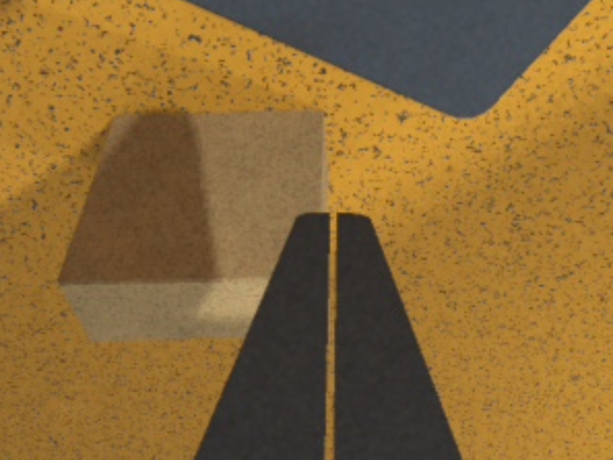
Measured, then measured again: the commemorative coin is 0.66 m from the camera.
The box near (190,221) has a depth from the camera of 0.224 m.
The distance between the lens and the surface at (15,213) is 0.308 m.
